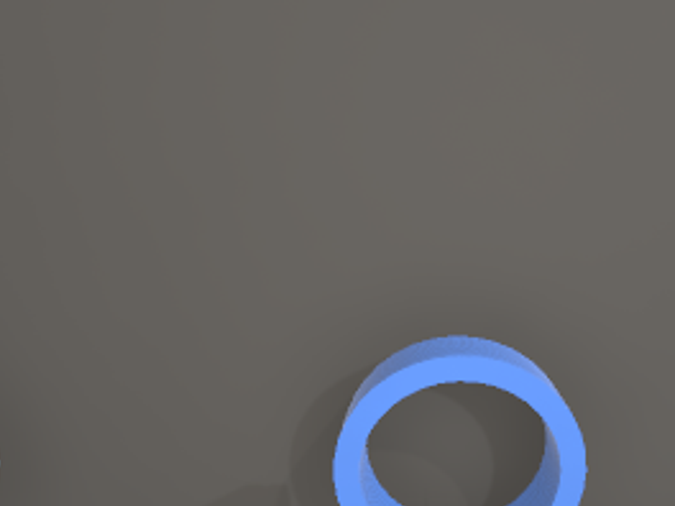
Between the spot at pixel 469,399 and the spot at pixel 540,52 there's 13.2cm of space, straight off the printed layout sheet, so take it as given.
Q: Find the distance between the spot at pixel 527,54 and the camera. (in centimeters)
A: Roughly 17.5cm
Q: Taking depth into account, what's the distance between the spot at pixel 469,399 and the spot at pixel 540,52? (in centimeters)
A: 13.2cm
